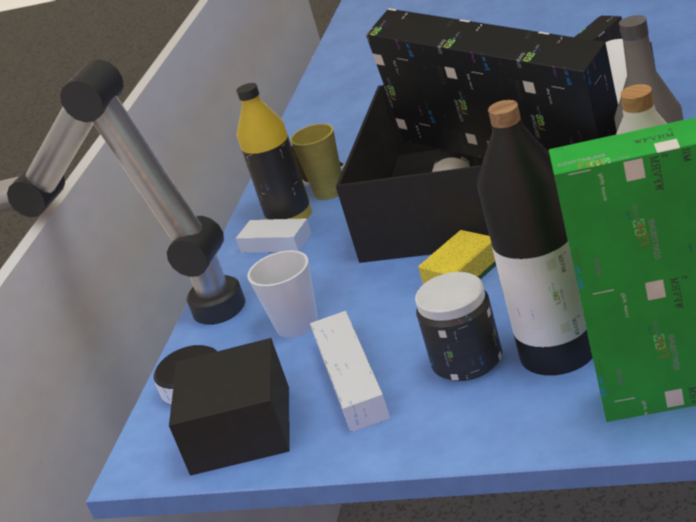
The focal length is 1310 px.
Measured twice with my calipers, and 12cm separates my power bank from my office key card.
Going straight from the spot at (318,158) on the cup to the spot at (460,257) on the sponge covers 35cm.
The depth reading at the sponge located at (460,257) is 163cm.
